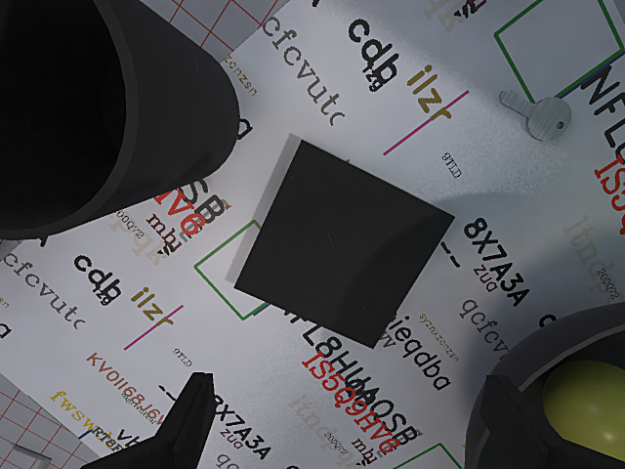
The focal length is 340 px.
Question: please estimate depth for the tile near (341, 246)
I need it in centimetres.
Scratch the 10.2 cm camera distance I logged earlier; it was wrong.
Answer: 20.6

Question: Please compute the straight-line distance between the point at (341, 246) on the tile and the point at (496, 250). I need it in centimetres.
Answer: 9.7

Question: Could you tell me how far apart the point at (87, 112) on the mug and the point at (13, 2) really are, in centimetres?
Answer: 6.6

